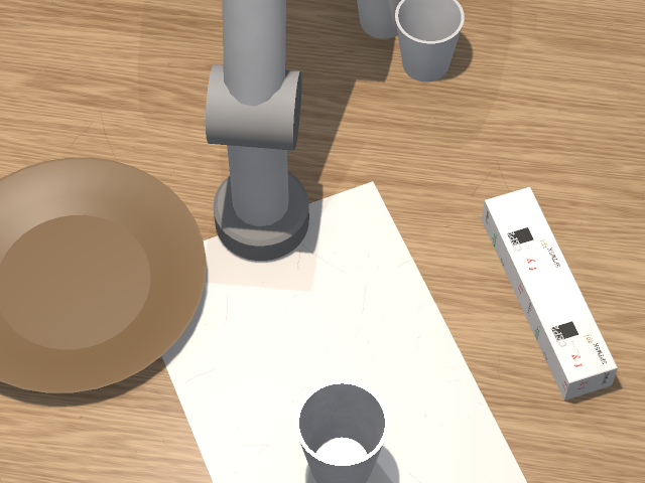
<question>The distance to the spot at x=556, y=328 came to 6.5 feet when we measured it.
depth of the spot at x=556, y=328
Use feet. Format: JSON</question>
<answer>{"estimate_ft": 6.5}</answer>
